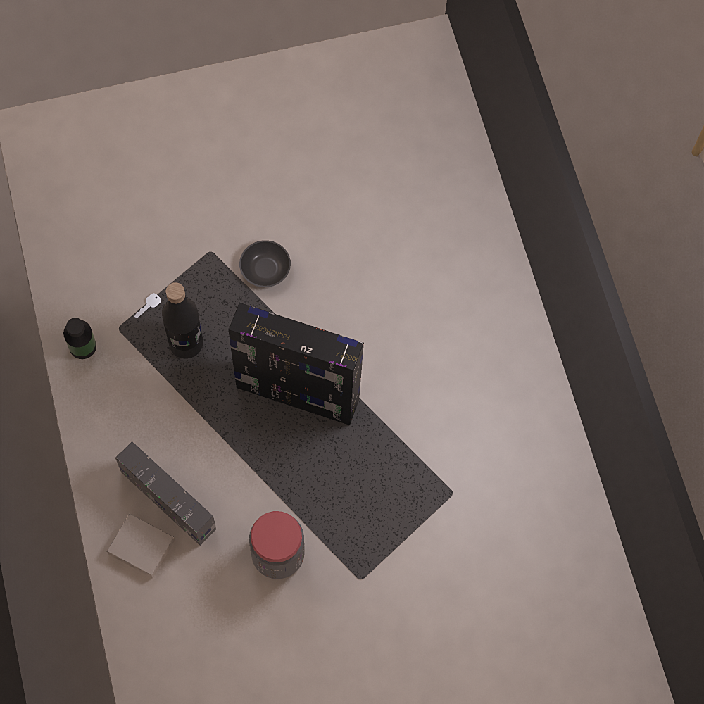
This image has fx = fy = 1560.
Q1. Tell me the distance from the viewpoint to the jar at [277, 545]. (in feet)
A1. roughly 8.2 feet

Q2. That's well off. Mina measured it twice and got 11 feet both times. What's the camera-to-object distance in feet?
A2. 11 feet

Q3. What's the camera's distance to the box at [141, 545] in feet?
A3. roughly 11.4 feet

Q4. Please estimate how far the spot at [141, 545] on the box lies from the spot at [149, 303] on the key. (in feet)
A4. roughly 2 feet

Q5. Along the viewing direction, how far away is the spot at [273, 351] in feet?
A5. roughly 10.9 feet

